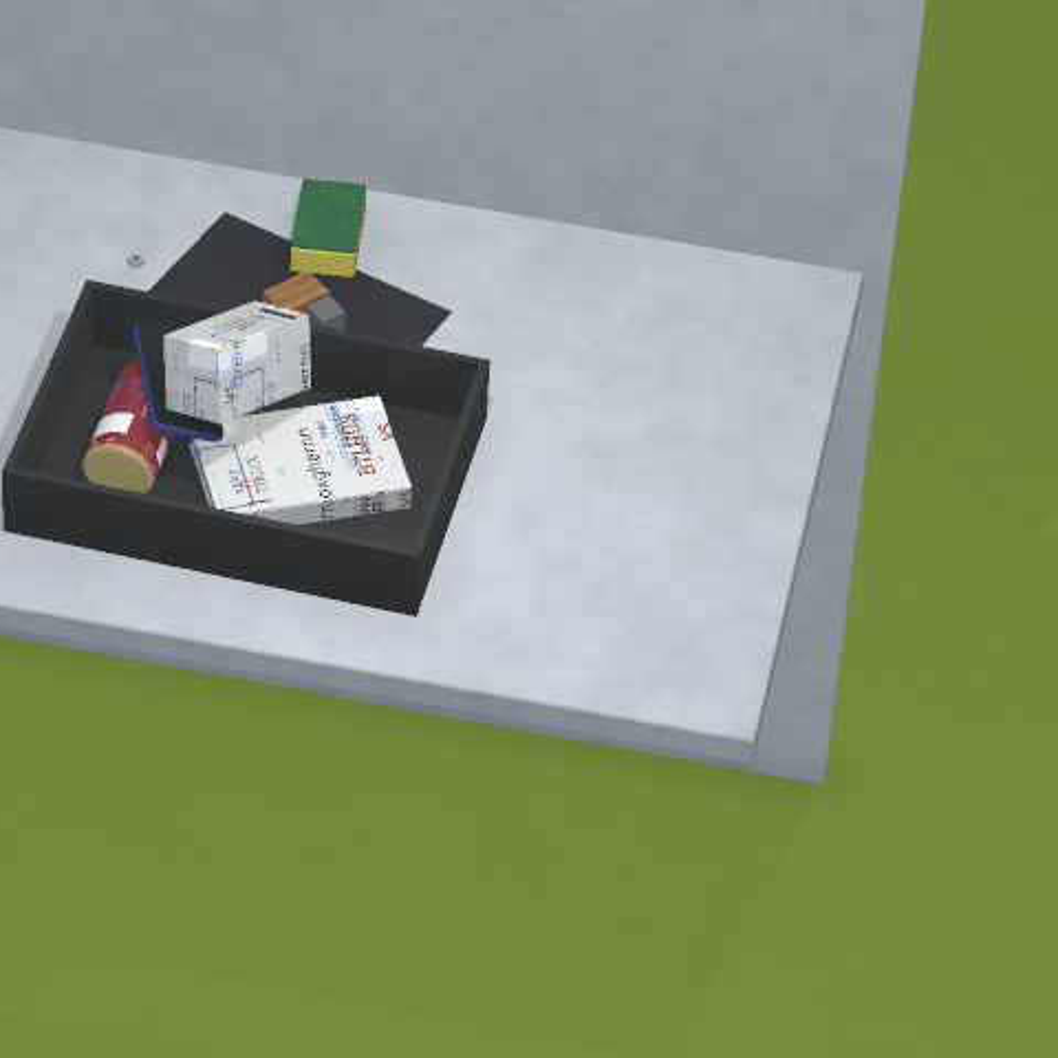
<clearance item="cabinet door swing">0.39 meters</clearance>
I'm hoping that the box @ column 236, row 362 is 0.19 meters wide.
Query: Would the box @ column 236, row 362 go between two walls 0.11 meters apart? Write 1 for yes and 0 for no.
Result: 1
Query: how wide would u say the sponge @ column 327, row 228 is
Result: about 0.06 meters
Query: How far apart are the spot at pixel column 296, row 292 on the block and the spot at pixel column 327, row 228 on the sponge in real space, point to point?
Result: about 0.08 meters
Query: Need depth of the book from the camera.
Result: about 4.91 meters
